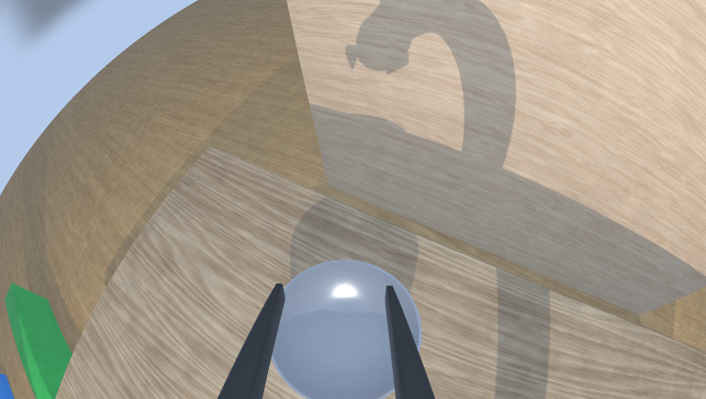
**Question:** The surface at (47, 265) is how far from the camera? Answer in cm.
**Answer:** It's roughly 103.8 cm from the lens.

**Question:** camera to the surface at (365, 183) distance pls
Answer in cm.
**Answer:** Maybe 103 cm.

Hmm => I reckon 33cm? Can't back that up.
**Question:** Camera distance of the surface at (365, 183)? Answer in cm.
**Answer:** About 103 cm from the camera.

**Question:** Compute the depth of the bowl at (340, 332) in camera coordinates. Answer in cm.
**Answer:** Somewhere near 32.4 cm.

